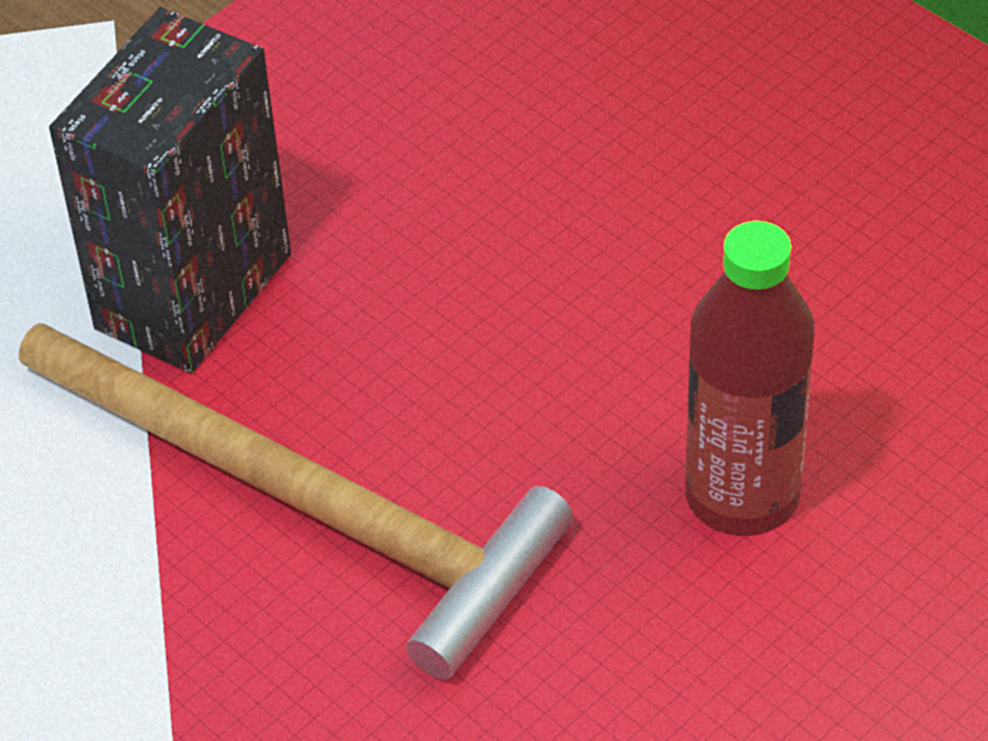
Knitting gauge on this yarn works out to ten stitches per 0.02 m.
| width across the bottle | 0.06 m. |
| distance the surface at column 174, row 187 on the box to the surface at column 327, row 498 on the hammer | 0.17 m. |
